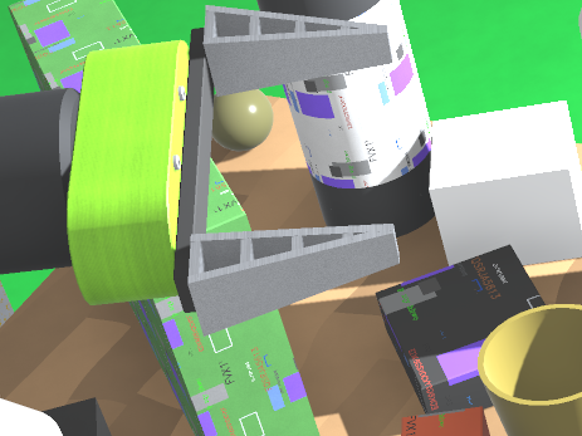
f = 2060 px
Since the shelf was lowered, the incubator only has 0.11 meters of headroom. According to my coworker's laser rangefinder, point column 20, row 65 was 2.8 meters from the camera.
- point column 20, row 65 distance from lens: 2.8 meters
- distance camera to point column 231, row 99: 1.27 meters
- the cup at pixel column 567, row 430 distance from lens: 0.94 meters
